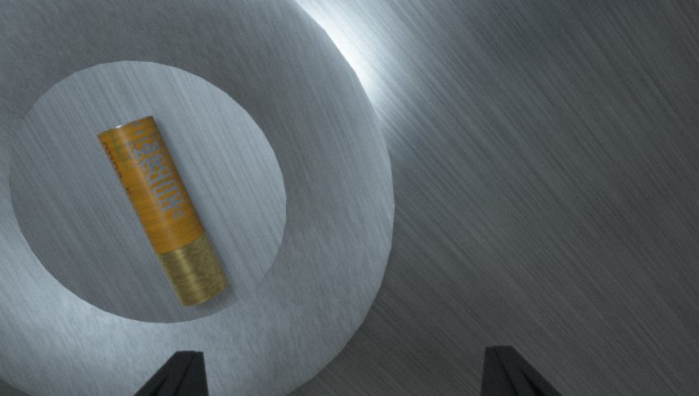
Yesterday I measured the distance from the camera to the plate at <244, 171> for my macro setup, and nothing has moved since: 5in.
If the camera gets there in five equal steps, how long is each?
1in.

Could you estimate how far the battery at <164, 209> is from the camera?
5in.

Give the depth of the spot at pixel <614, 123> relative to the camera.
5in.

